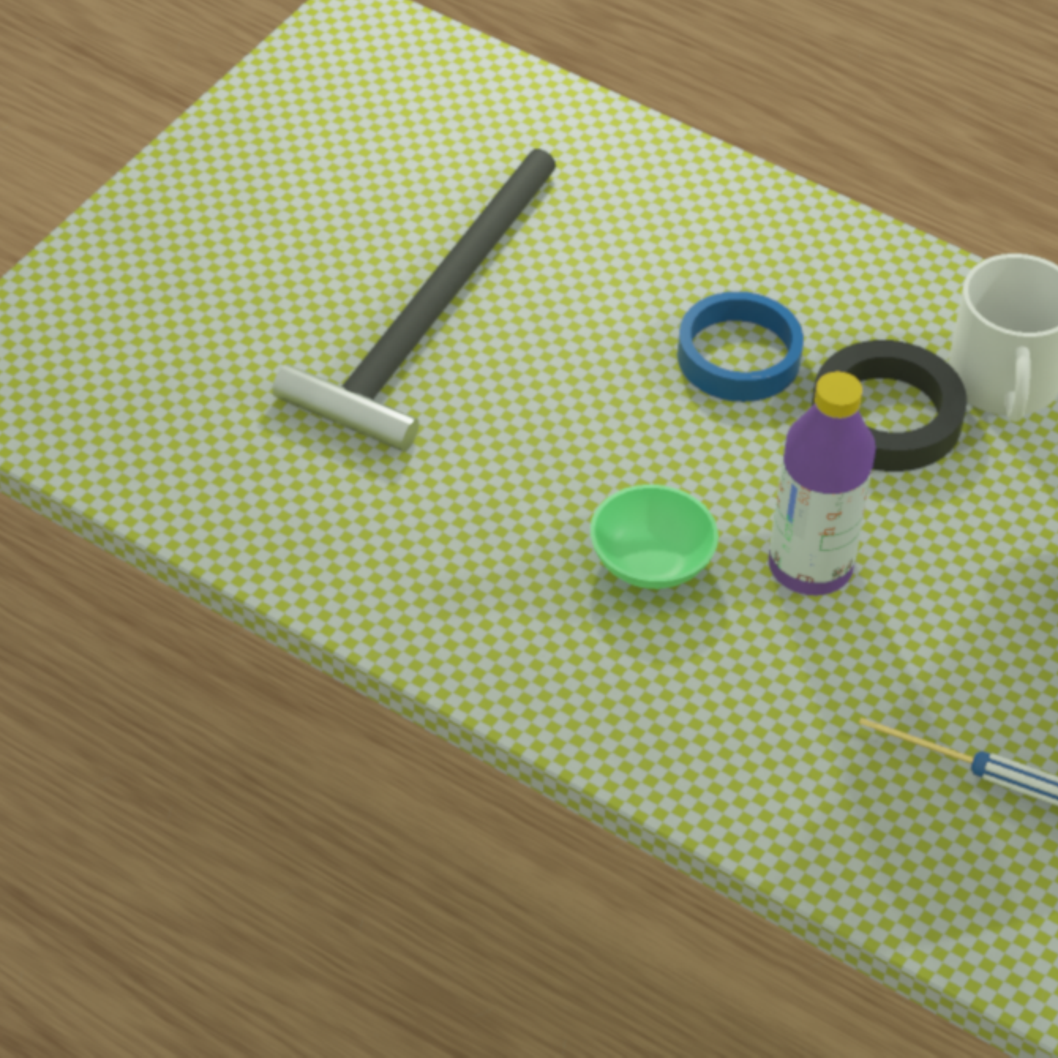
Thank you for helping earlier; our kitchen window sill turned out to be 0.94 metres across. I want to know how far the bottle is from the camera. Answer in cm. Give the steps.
Actual size ~ 6.0 cm
Edges: (780, 477), (867, 490)
Apparent size = sqrt((867 - 780)**2 + (490 - 477)**2) = 88 px
Focal length ~ 3170 px
Depth = focal length * actual size / apparent size = 3170 * 6.0 / 88 = 216.1 cm
